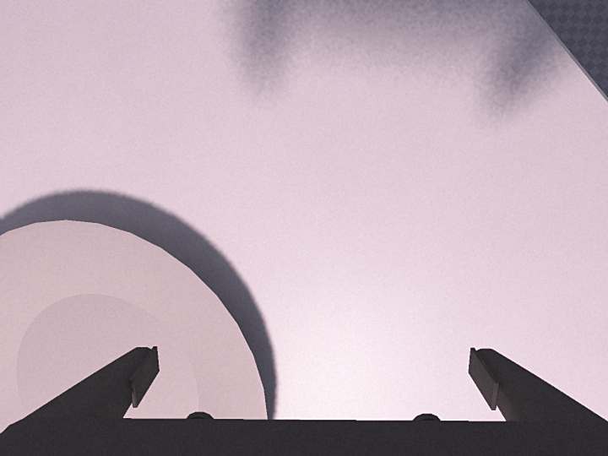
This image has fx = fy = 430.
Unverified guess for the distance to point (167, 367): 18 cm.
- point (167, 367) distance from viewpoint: 24.2 cm
